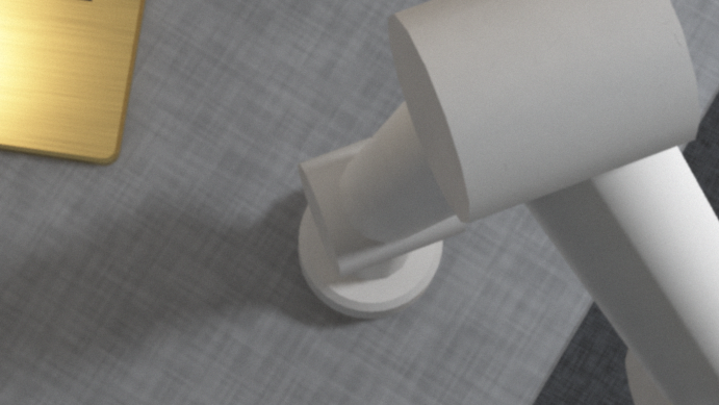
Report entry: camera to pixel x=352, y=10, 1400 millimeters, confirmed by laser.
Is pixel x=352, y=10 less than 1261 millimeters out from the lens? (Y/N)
N.
